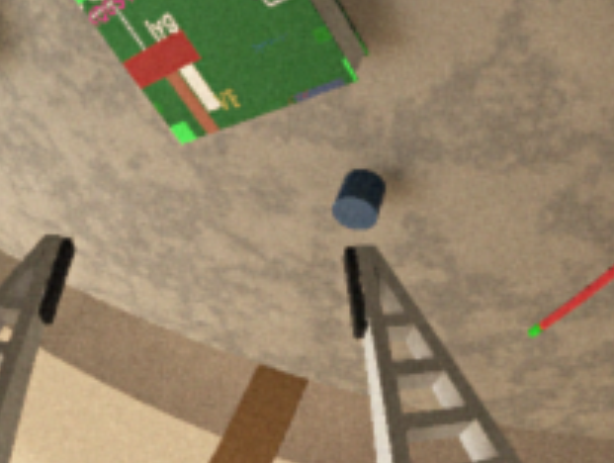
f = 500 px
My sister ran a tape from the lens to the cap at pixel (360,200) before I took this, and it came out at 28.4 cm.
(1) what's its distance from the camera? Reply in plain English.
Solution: Depth: 28.4 cm.
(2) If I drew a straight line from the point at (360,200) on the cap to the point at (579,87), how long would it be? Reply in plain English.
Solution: Straight line: 13.5 cm.
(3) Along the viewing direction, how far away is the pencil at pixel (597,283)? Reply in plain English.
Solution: 30.3 cm from the camera.
